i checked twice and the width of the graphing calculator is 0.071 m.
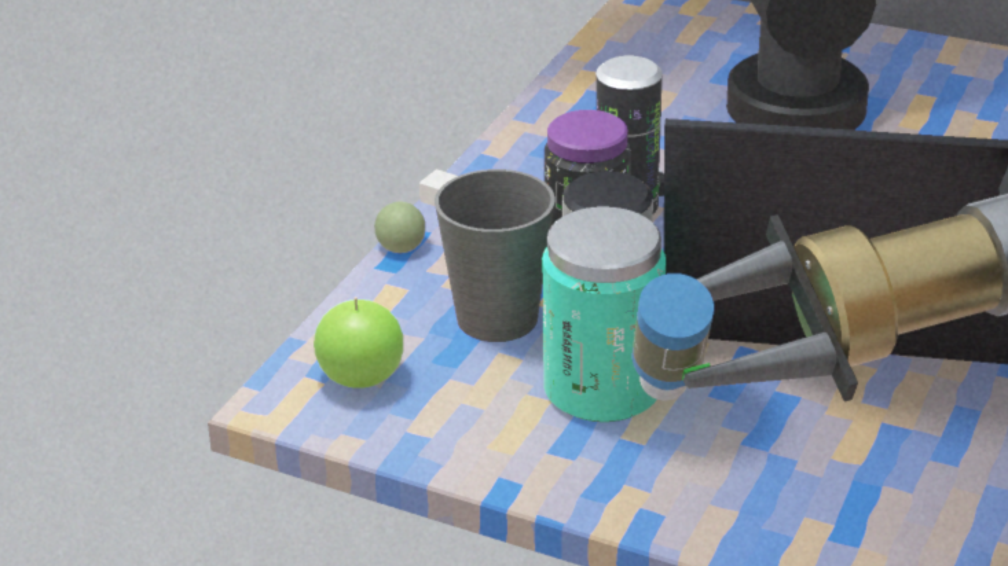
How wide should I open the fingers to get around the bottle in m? 0.041
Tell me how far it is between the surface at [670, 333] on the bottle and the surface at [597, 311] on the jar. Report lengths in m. 0.189
